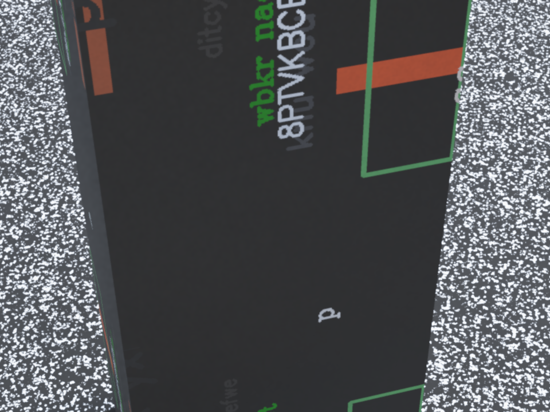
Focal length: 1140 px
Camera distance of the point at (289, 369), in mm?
Roughly 263mm
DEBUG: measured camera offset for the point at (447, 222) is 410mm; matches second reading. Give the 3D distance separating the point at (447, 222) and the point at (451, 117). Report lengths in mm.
Roughly 199mm
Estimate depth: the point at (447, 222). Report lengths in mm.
410mm
